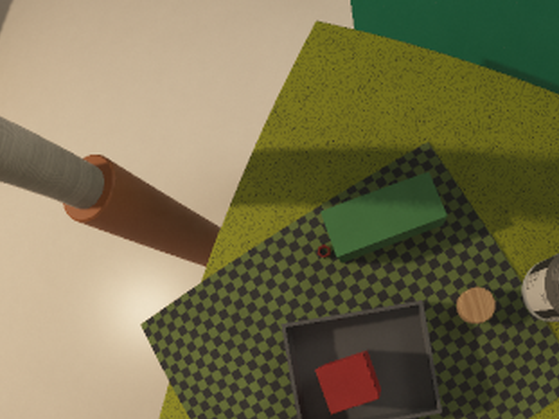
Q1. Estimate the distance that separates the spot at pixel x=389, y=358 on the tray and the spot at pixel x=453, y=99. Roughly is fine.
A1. 12 inches.

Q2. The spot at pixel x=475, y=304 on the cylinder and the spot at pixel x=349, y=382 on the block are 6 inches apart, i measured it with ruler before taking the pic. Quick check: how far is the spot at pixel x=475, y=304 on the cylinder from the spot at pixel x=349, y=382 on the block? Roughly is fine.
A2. 6 inches.

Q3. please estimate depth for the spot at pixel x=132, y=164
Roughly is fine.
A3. 62 inches.

